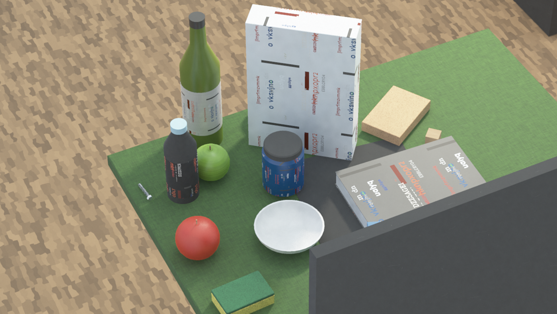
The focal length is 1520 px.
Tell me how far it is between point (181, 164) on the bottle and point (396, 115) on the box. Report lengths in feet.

It comes to 1.5 ft.

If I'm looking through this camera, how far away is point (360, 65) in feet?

14.5 ft or so.

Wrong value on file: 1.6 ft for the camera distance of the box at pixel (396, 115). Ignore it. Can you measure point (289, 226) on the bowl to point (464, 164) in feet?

About 1.2 ft.

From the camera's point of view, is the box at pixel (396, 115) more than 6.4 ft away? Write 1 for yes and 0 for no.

1

